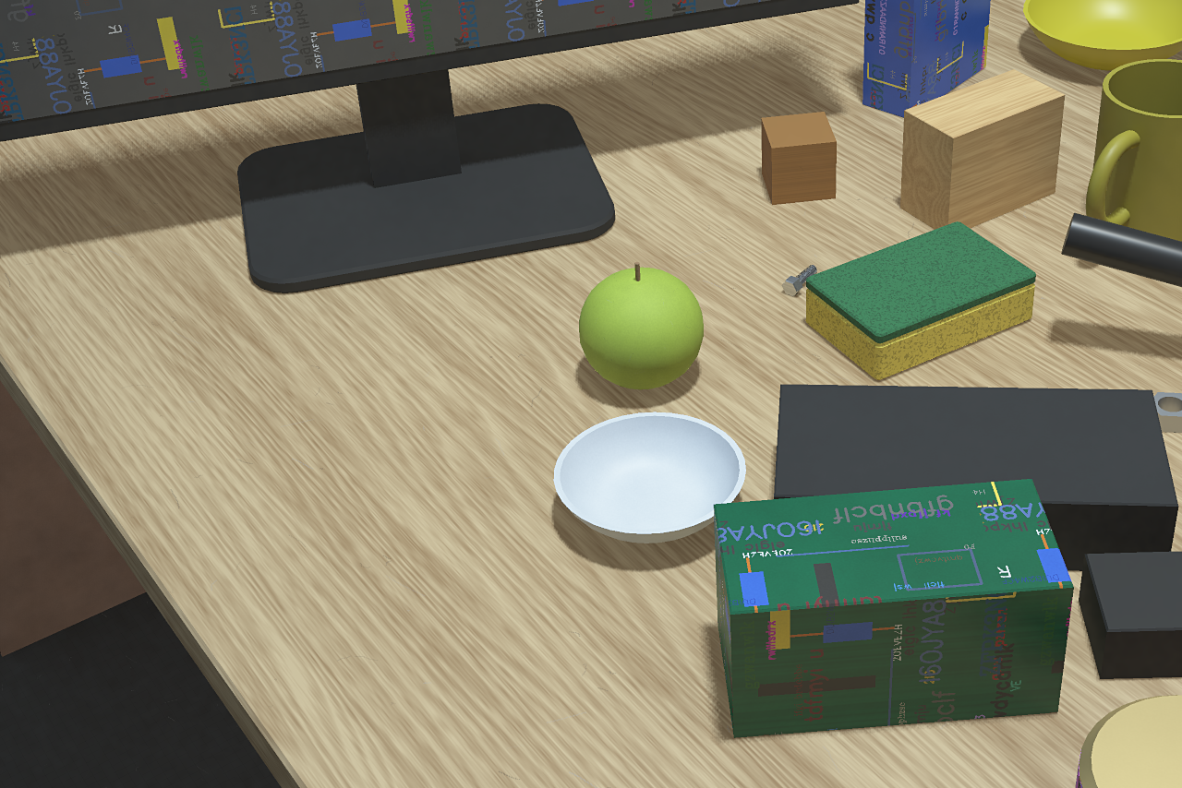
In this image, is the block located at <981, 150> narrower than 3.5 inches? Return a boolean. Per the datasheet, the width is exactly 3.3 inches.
true
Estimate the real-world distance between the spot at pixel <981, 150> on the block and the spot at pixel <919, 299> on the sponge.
4.4 inches
